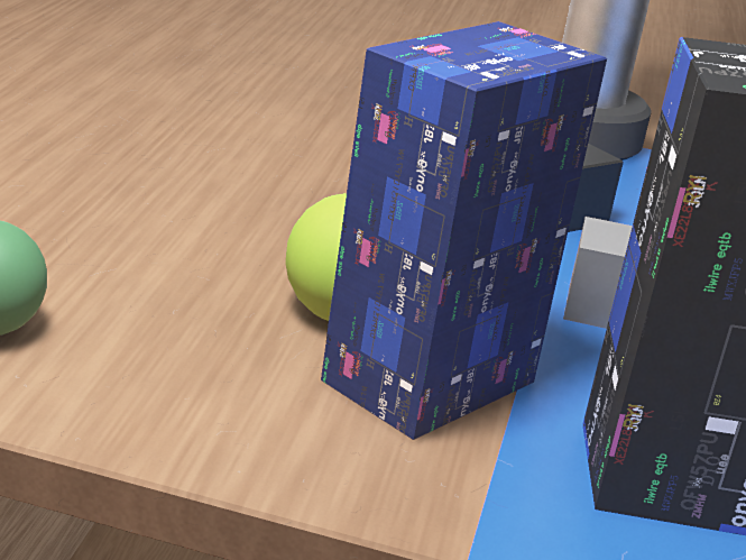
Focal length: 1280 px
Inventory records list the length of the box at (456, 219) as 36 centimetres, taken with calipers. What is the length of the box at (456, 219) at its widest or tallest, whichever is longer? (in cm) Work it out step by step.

True size ≈ 36.0 cm (given)
Answer: 36.0 cm
